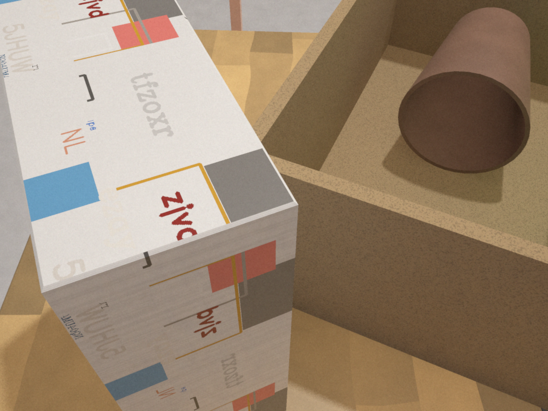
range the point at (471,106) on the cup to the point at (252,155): 34.7 centimeters.
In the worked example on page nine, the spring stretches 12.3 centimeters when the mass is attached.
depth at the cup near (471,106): 42.6 centimeters.
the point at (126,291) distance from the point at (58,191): 2.8 centimeters.
